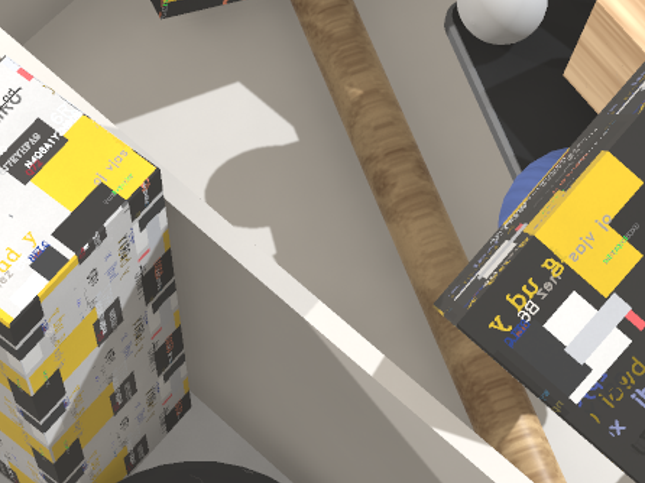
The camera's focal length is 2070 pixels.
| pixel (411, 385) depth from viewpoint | 64 cm |
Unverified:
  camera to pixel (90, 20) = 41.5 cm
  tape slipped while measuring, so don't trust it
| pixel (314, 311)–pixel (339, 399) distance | 4.5 cm |
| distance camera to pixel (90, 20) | 89 cm |
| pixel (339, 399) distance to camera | 68.3 cm |
